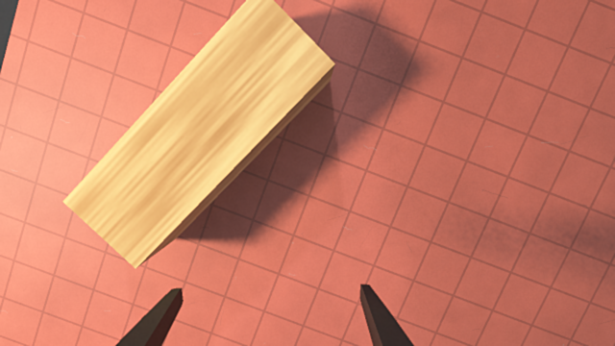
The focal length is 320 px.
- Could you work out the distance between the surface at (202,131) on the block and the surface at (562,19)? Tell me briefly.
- Estimated: 231 mm.
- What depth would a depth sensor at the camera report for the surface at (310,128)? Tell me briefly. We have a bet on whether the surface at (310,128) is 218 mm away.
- About 212 mm from the camera.
